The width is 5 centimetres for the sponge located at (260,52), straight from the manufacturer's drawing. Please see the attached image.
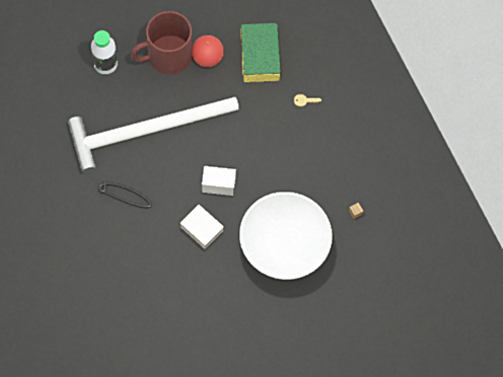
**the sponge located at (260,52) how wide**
5 centimetres

